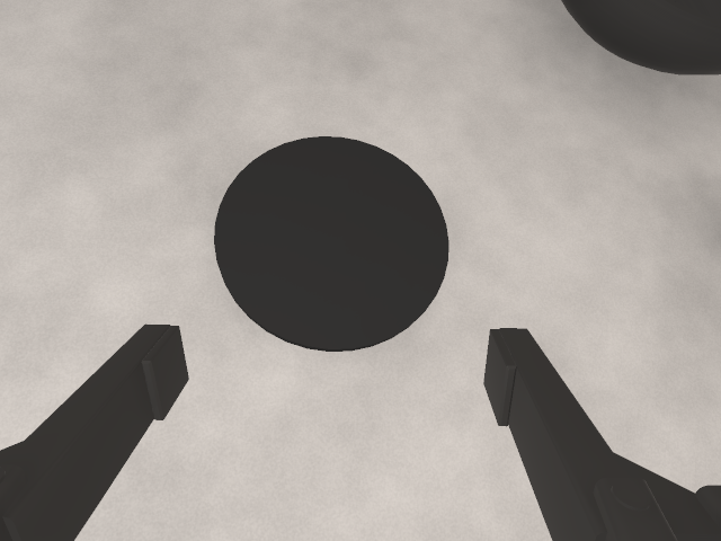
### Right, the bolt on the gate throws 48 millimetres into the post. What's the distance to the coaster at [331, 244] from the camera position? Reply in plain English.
In camera coordinates, the coaster at [331, 244] has a depth of 170 millimetres.

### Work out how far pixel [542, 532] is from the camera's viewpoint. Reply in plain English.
The camera is separated from pixel [542, 532] by 148 millimetres.

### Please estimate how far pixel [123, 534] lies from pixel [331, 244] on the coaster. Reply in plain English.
In the real scene, pixel [331, 244] on the coaster and pixel [123, 534] are separated by 111 millimetres, point to point.

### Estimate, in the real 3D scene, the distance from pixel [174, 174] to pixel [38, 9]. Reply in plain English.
A straight line from pixel [174, 174] to pixel [38, 9] would be 102 millimetres long.

